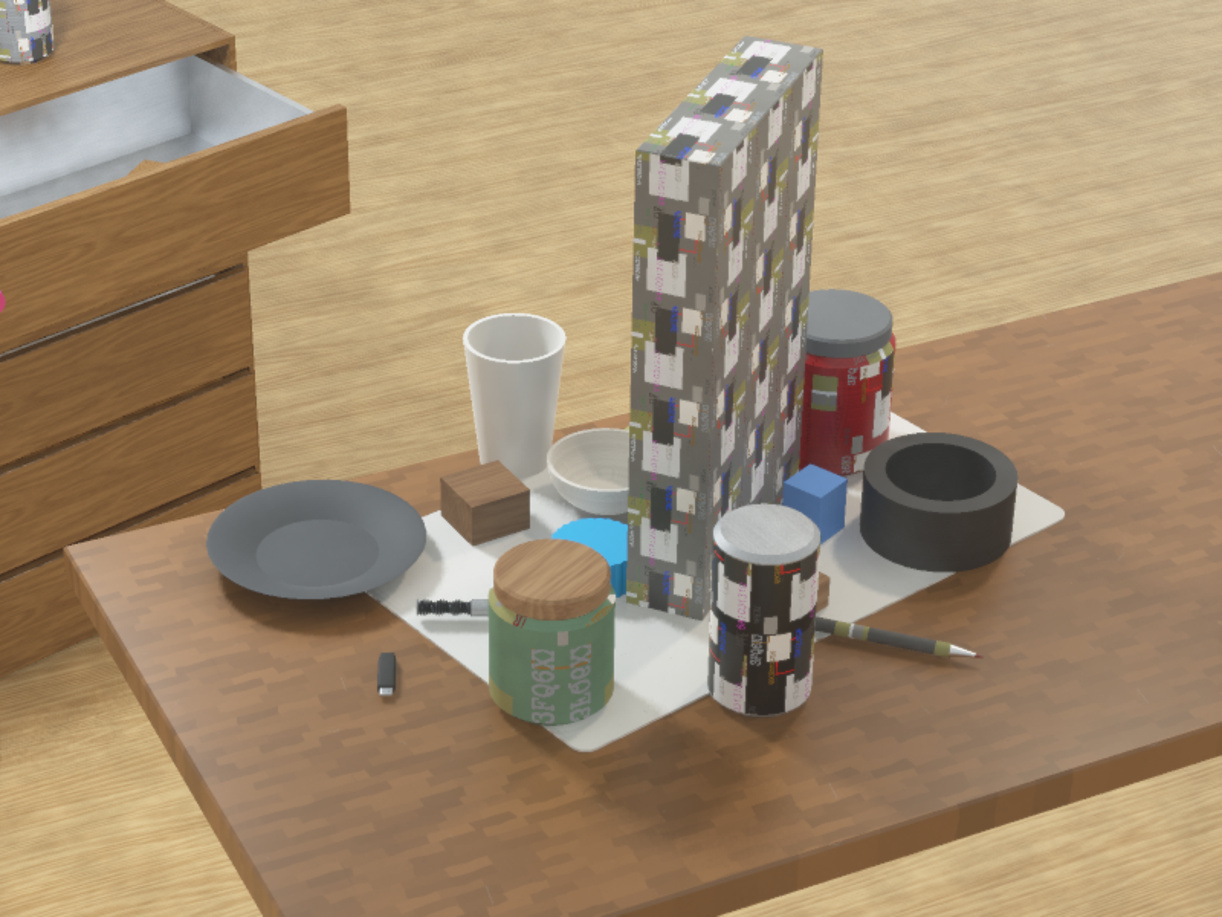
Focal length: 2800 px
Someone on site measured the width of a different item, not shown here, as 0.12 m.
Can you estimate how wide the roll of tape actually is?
0.1 m
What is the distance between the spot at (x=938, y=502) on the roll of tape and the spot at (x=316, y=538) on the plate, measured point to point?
0.42 m
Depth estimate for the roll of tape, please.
1.89 m
